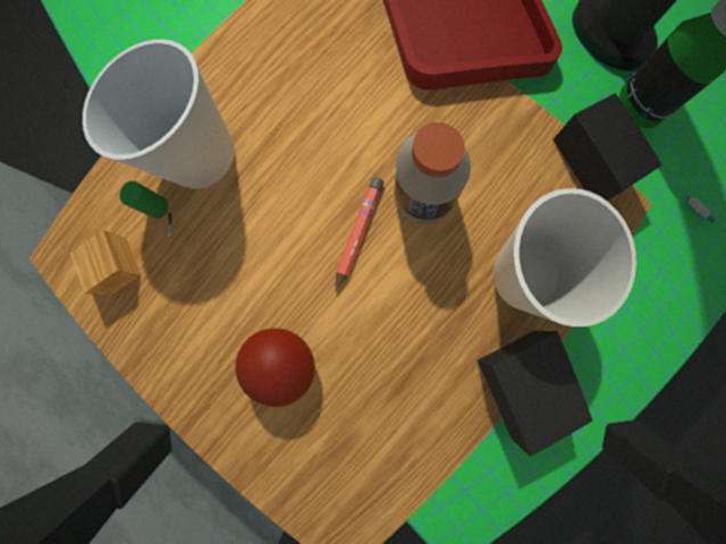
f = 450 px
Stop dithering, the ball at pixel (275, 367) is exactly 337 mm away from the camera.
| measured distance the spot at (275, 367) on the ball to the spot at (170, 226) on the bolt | 192 mm |
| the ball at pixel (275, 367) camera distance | 337 mm |
